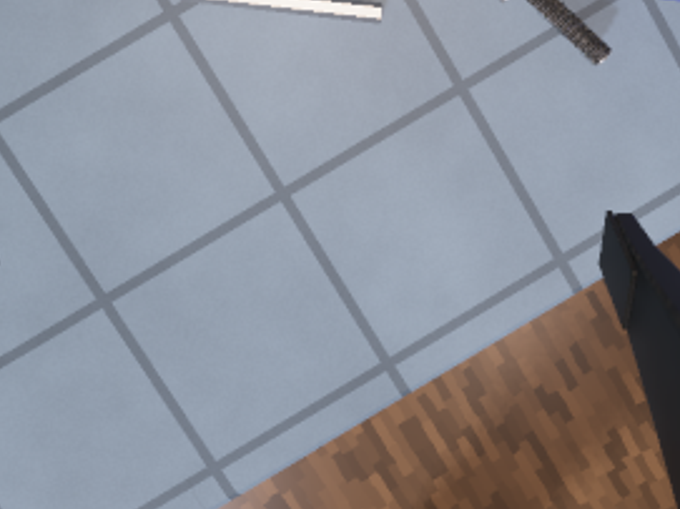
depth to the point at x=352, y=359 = 0.242 meters
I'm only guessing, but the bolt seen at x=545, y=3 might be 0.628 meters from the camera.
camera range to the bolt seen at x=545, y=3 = 0.213 meters
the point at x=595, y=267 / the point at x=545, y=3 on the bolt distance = 0.07 meters
